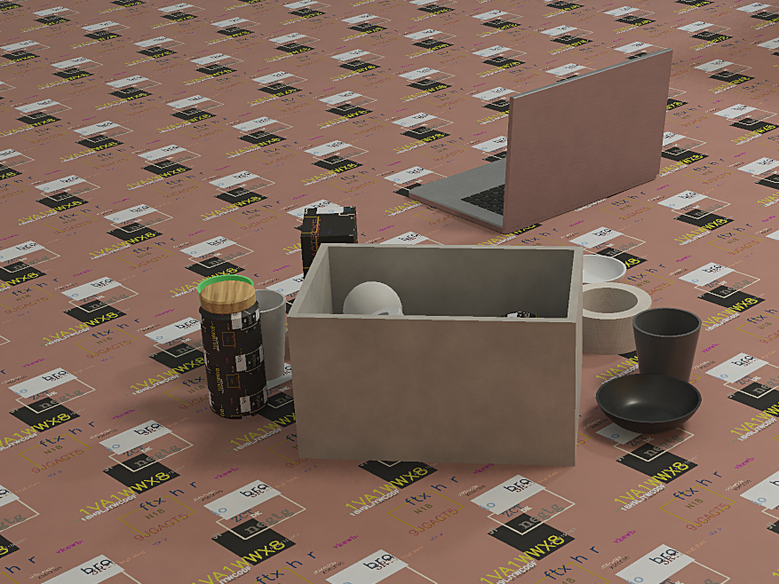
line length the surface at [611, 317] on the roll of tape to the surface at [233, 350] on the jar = 0.46 meters
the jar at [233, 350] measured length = 0.16 meters
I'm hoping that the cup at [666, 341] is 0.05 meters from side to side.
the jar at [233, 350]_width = 0.07 meters
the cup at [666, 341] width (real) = 0.07 meters
